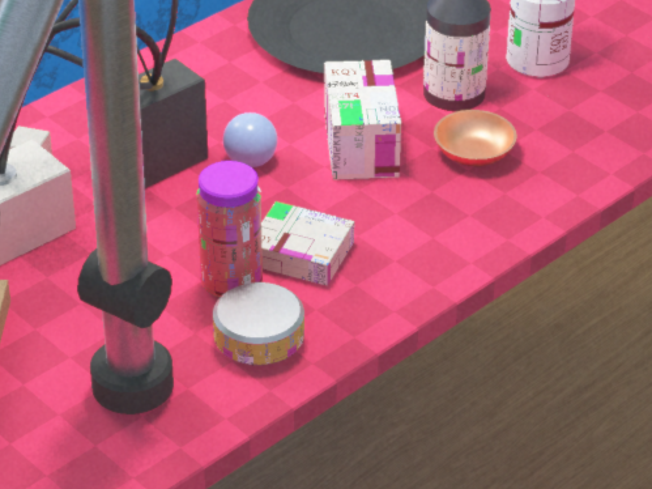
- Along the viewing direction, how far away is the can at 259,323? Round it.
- 6 ft.
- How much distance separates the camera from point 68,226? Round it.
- 6 ft.
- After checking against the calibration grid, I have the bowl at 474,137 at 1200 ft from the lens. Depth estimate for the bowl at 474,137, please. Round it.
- Roughly 7 ft. The 1200 ft figure must have the wrong number or unit.
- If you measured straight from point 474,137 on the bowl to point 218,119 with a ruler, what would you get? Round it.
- 1 ft.
